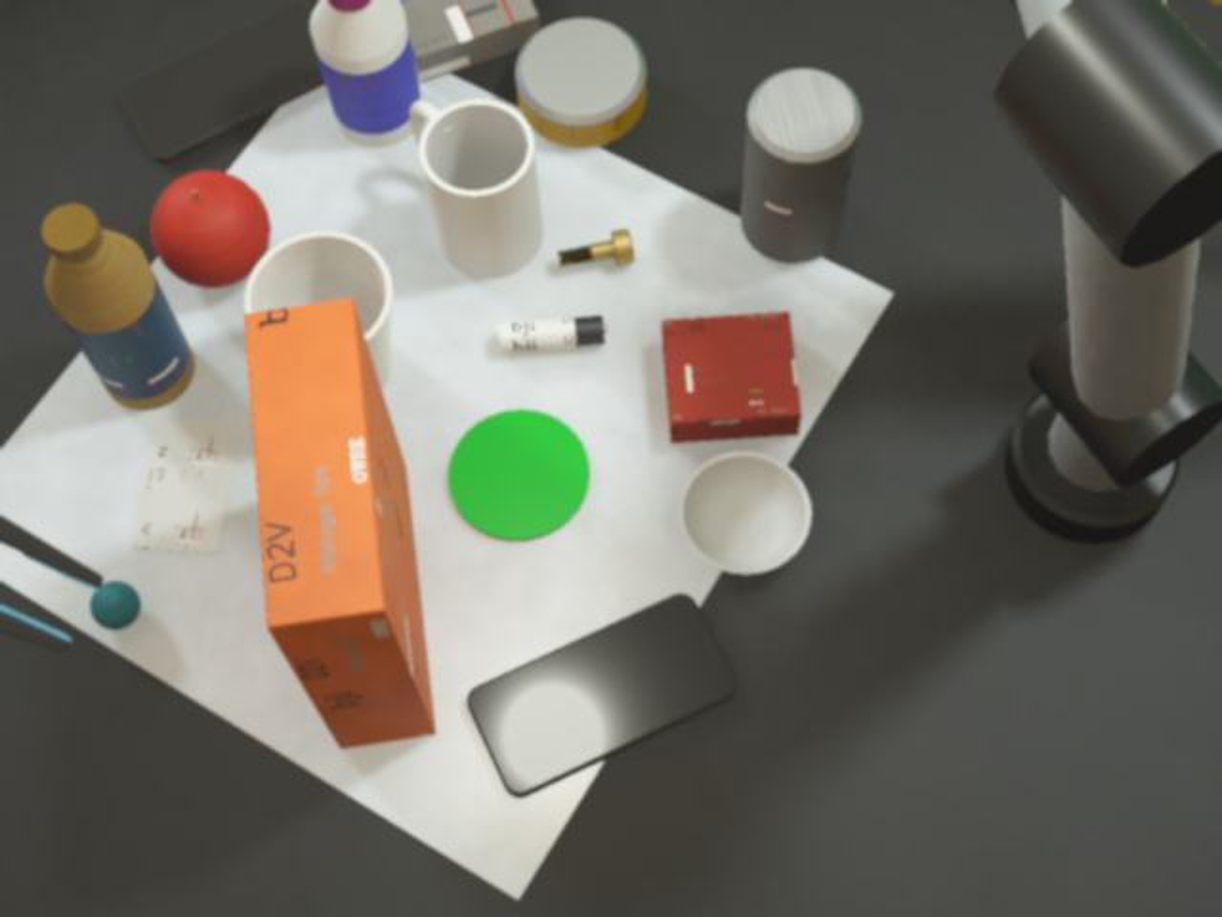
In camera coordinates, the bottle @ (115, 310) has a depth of 1011 mm.
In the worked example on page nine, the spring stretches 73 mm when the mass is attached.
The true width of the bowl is 77 mm.
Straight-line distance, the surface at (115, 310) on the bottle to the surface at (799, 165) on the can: 397 mm.
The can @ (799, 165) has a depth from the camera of 1042 mm.
